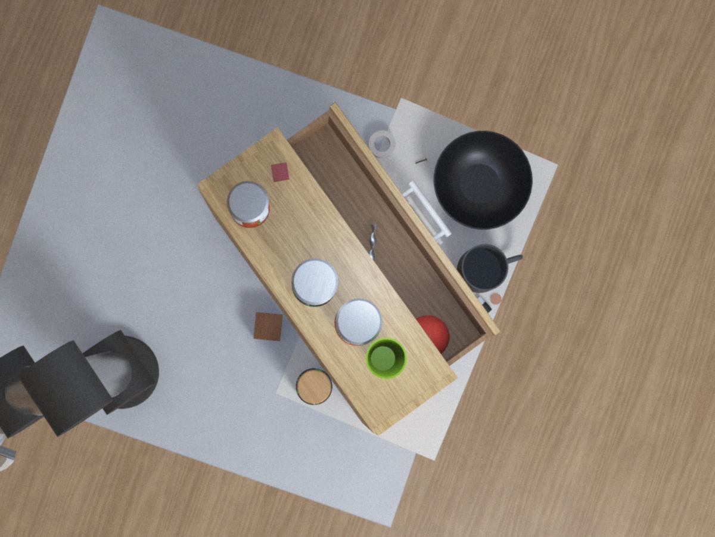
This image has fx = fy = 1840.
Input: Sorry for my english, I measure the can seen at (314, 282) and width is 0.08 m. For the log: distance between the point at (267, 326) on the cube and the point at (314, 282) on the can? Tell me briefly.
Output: 0.71 m
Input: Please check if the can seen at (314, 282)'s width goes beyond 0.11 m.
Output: No.
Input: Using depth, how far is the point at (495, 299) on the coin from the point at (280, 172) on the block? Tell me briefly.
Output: 0.83 m
